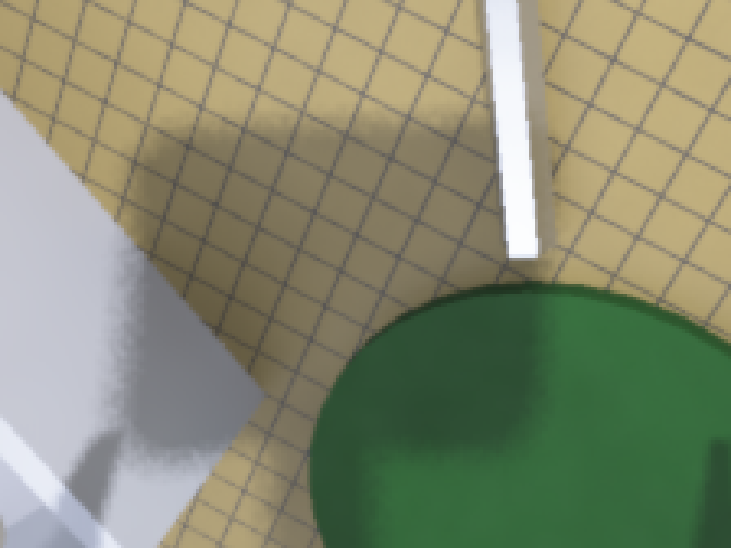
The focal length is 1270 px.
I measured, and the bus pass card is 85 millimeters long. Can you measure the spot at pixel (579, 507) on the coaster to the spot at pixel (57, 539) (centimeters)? roughly 9.3 cm
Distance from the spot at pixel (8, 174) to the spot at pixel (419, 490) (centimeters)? roughly 9.2 cm
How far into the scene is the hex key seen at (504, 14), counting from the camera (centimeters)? roughly 18.1 cm
